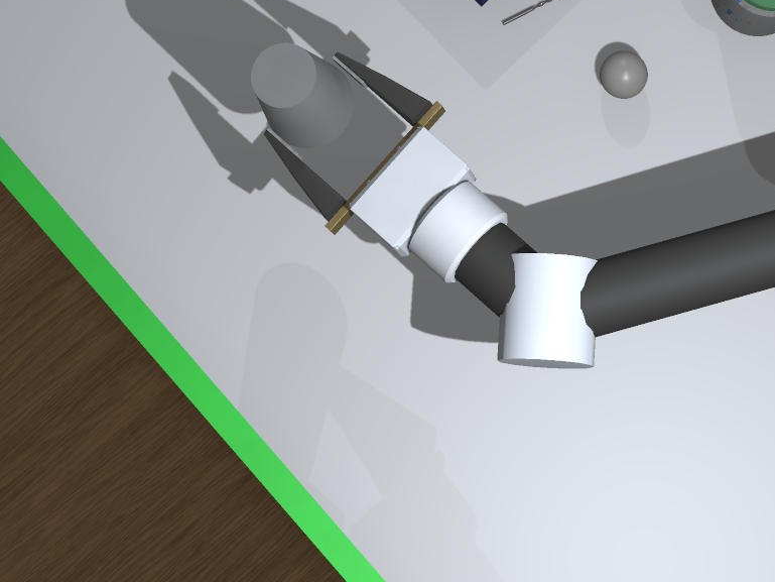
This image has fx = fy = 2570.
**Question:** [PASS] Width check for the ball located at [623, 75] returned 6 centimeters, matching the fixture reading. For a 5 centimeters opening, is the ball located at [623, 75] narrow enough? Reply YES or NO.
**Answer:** NO.

